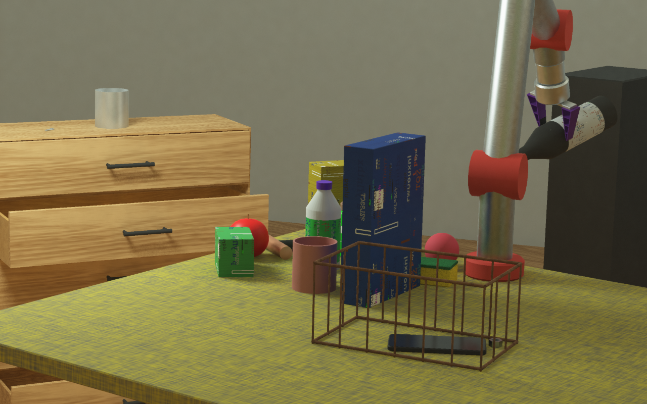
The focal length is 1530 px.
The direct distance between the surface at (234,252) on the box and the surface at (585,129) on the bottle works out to 3.1 feet.
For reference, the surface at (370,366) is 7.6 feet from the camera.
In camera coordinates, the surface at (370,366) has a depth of 7.6 feet.
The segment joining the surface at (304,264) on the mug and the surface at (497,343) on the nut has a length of 1.5 feet.
